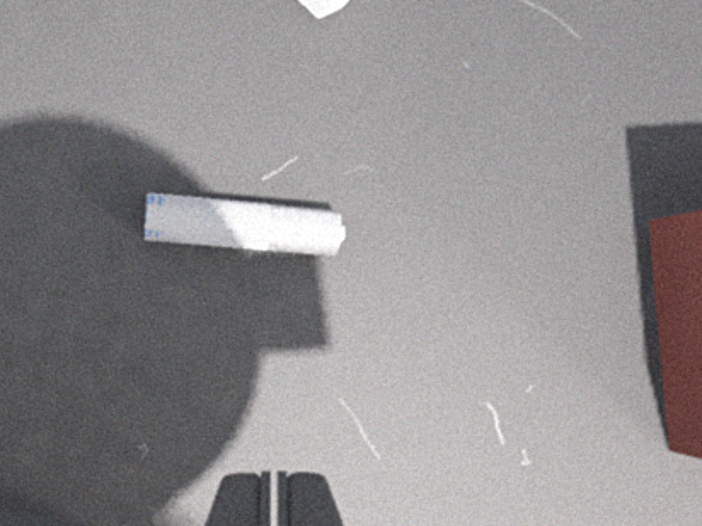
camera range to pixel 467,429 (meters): 0.215
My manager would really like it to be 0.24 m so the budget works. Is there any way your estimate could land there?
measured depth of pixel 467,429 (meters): 0.215
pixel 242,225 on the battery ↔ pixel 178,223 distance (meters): 0.014
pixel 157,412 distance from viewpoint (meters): 0.198
